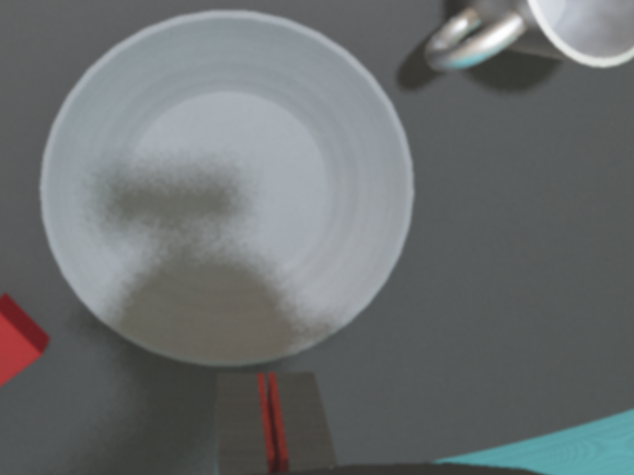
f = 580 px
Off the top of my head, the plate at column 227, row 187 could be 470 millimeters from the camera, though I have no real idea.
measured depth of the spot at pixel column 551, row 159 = 301 millimeters
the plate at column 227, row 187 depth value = 272 millimeters
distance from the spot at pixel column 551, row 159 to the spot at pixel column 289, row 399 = 254 millimeters
